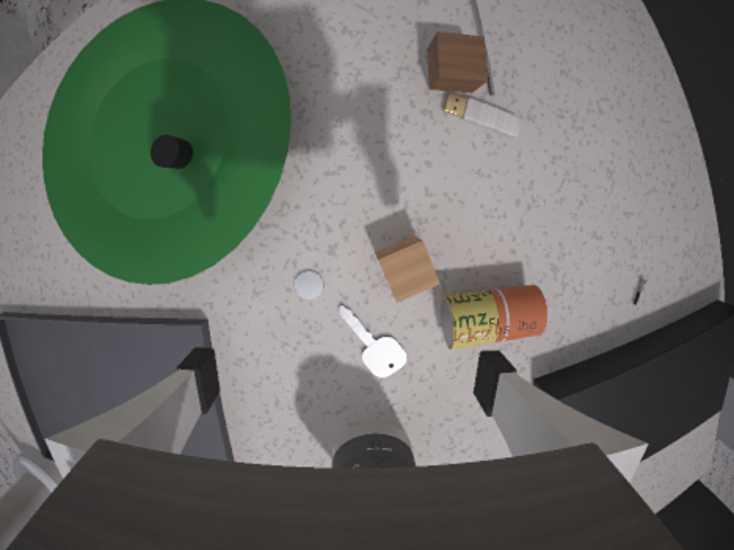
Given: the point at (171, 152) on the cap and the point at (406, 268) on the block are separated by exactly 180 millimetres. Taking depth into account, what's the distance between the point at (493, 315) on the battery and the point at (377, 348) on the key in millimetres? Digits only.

93

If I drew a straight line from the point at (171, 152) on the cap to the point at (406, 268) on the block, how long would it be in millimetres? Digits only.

180

